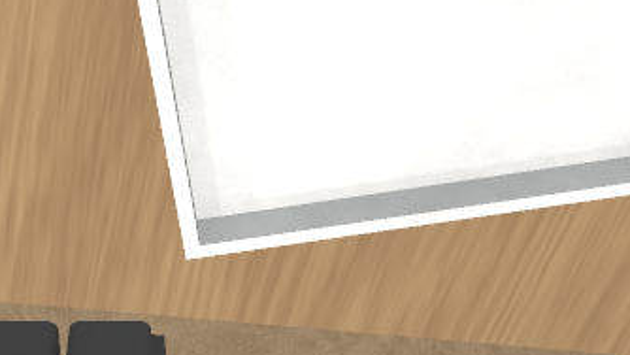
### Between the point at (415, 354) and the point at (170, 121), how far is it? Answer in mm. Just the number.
616

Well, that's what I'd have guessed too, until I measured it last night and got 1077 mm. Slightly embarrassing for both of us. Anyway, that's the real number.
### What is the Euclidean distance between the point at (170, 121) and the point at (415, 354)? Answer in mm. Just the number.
1077

